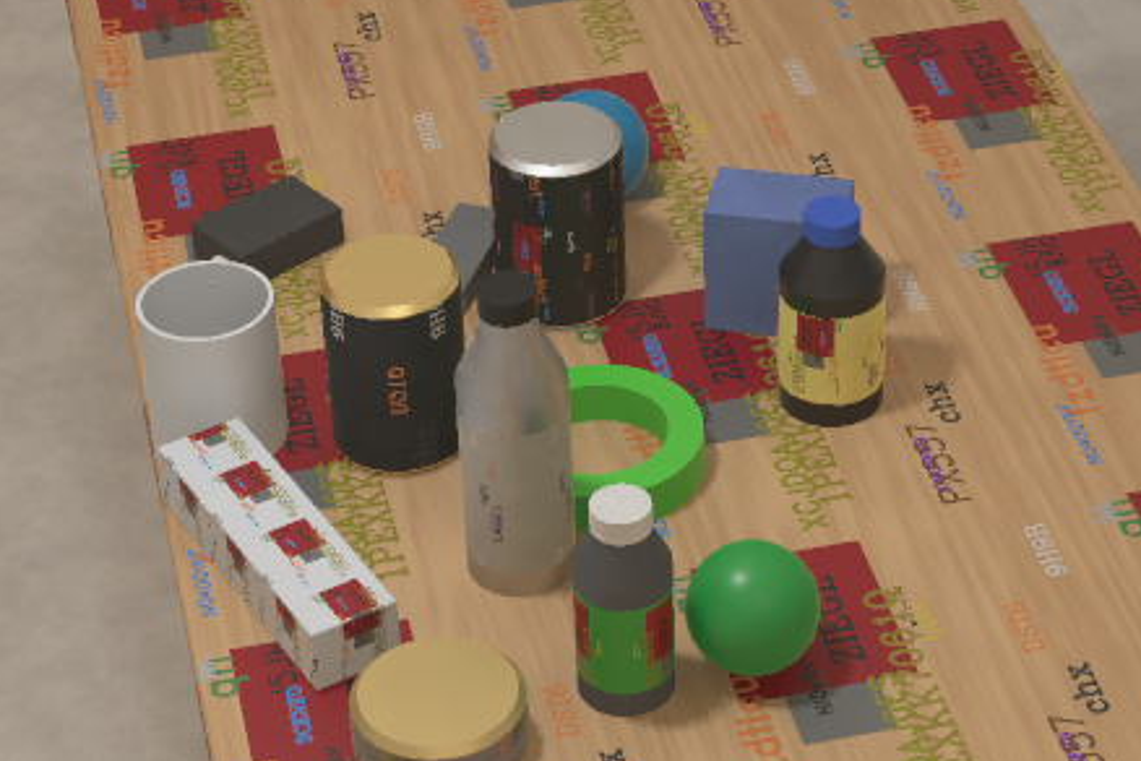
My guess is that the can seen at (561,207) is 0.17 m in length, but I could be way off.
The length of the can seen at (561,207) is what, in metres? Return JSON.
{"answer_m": 0.13}
